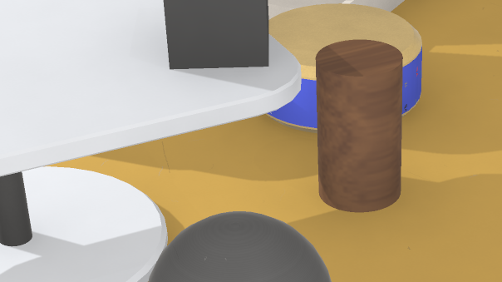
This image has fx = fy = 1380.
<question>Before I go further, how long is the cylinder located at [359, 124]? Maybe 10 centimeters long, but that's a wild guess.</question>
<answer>7.4 centimeters</answer>
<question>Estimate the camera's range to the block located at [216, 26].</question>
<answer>49.8 centimeters</answer>
